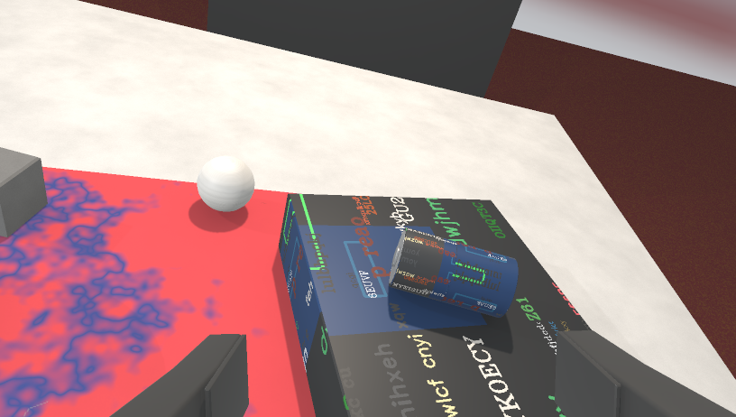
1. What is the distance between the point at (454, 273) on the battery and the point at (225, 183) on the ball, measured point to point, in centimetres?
17.1 cm
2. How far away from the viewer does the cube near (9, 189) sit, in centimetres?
28.6 cm
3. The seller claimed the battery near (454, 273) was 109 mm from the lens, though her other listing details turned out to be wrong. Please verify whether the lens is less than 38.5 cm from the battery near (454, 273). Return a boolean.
true
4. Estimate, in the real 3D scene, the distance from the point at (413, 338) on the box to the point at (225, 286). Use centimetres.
12.6 cm
